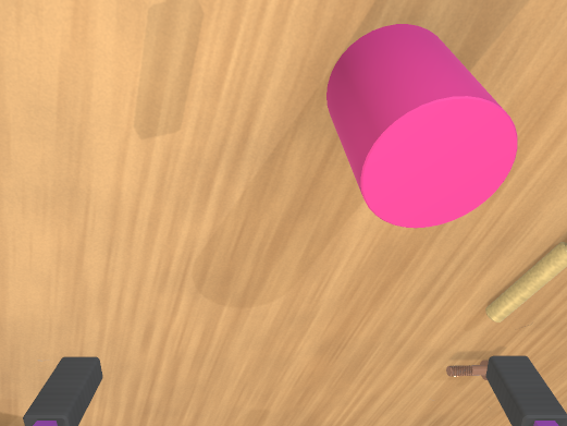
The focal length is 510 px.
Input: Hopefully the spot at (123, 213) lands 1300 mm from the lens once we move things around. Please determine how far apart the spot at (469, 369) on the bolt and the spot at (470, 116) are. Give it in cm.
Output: 17.1 centimeters
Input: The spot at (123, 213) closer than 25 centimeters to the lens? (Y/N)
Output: Y
